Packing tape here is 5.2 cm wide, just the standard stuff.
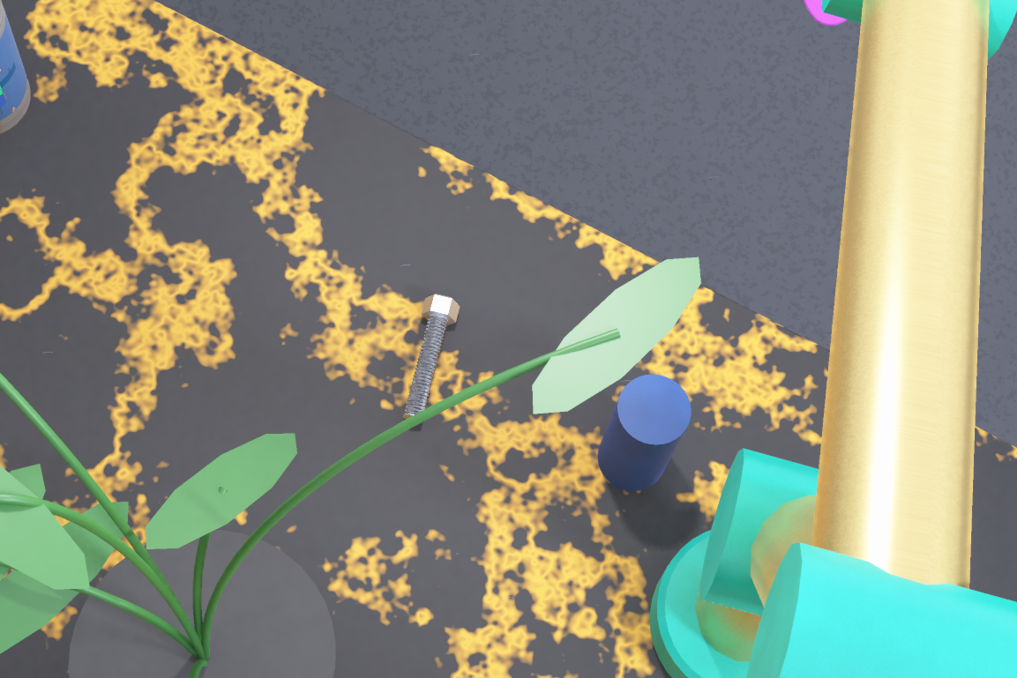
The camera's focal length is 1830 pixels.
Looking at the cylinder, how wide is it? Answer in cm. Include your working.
Distance from the camera ≈ 101.4 cm
Endpoints: (611, 416), (675, 448)
Size in pixels = √((675 - 611)² + (448 - 416)²) = 72 px
Real size = distance from the camera × size in pixels / focal length = 101.4 × 72 / 1830 = 4.0 cm
